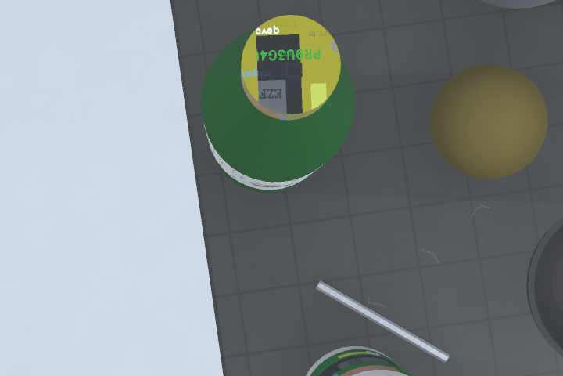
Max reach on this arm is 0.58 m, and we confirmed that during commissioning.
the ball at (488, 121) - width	0.06 m
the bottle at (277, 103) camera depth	0.32 m
